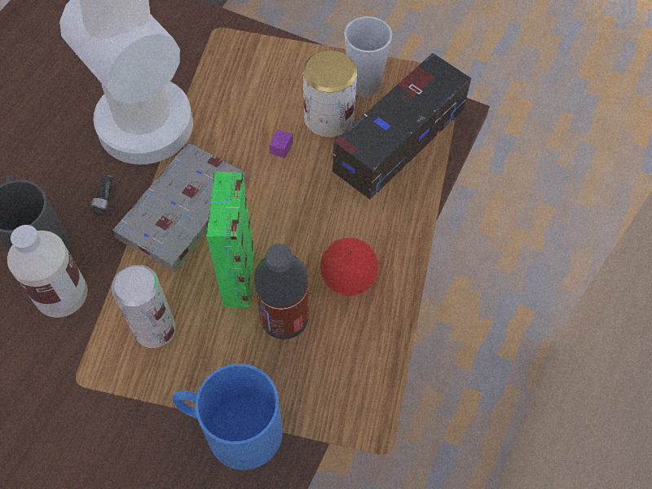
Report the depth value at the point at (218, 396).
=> 94.3 cm
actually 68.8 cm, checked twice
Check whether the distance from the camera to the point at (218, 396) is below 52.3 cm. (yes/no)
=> No
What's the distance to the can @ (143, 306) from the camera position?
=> 66.3 cm
